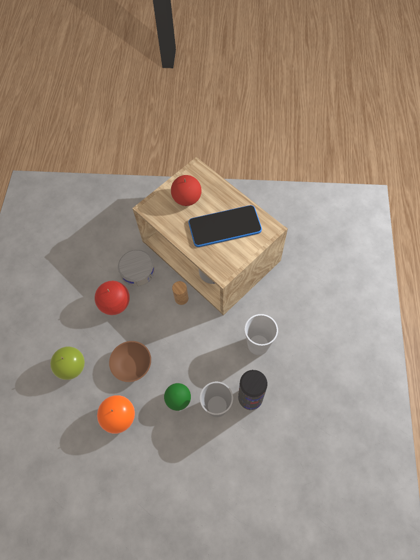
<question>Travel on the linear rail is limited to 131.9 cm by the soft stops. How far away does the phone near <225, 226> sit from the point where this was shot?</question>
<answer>approx. 106.2 cm</answer>
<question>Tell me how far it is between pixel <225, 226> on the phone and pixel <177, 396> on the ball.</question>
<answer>approx. 37.3 cm</answer>
